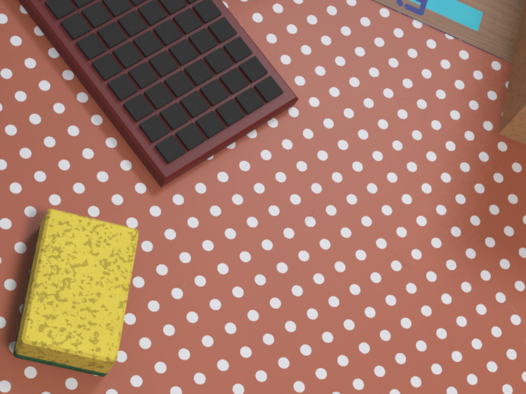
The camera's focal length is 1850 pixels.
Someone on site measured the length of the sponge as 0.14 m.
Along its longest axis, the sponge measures 0.14 m.
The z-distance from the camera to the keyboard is 1.86 m.
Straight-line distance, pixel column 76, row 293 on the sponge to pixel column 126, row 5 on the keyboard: 0.32 m.
